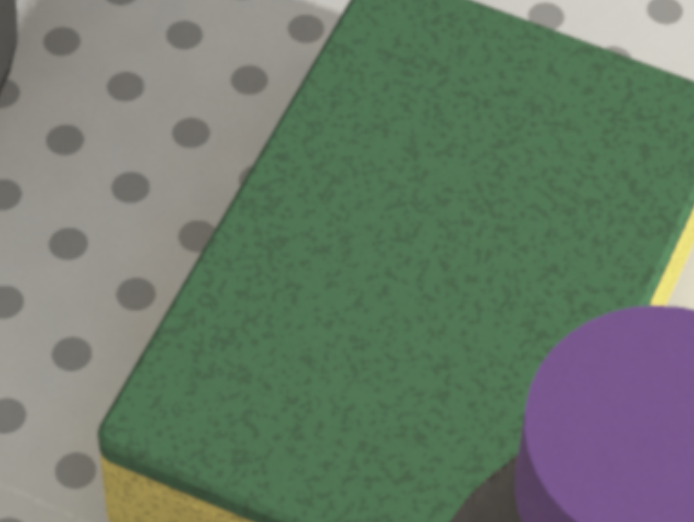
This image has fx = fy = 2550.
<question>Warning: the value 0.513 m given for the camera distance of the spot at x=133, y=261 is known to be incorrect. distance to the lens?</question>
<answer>Maybe 0.434 m.</answer>
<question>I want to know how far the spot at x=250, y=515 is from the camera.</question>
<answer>Around 0.379 m.</answer>
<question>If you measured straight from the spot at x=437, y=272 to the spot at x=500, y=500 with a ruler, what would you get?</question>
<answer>~0.12 m</answer>
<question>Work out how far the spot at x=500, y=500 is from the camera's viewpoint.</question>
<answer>Looks like 0.283 m.</answer>
